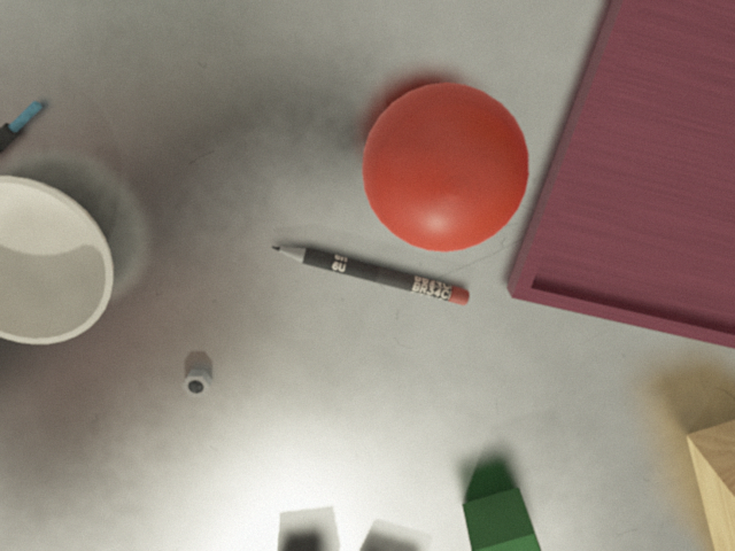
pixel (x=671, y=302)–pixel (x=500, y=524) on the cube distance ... 6 inches
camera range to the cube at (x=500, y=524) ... 13.6 inches
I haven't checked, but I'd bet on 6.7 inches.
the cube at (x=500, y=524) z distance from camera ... 13.6 inches
